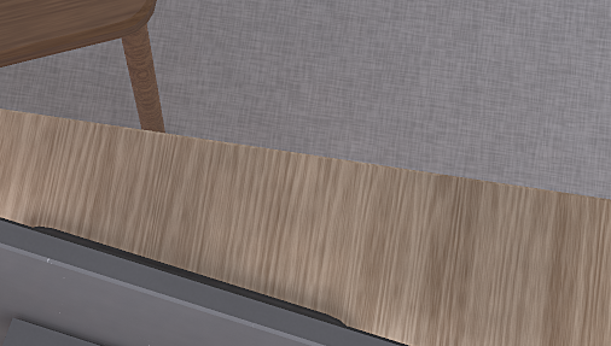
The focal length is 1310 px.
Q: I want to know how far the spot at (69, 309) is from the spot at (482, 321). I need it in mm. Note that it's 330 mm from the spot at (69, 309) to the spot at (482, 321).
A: I get 330 mm.
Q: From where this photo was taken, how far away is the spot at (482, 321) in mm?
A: Depth: 646 mm.
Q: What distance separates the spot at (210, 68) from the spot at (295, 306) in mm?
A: It comes to 837 mm.
